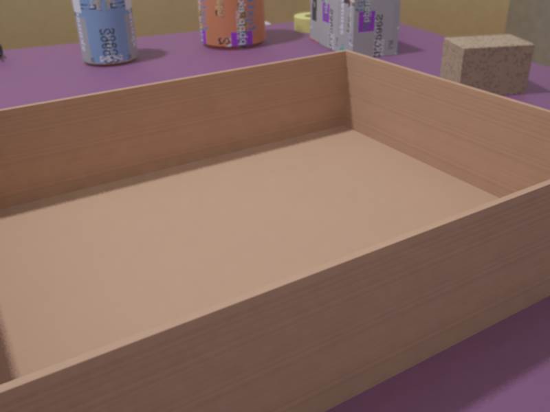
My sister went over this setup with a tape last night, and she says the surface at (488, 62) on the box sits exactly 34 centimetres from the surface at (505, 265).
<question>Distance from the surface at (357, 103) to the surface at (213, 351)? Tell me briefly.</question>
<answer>Straight line: 31.4 centimetres.</answer>
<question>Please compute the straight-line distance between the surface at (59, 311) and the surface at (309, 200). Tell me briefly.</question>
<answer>15.9 centimetres</answer>
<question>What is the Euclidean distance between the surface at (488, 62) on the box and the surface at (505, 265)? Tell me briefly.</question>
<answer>34 centimetres, as you mentioned.</answer>
